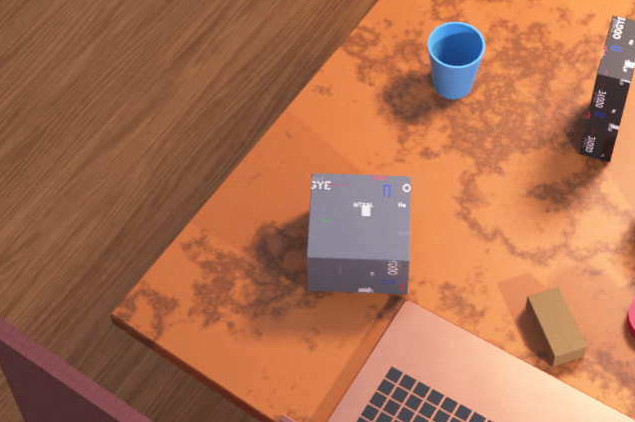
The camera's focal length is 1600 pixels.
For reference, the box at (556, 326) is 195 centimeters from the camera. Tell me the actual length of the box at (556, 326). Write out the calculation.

Depth ≈ 195.0 cm, as given
Edge pixels: (540, 292), (571, 360)
Apparent size = √((571 - 540)² + (360 - 292)²) = 75 px
Actual size = depth × apparent size / focal length = 195.0 × 75 / 1600 = 9.1 cm
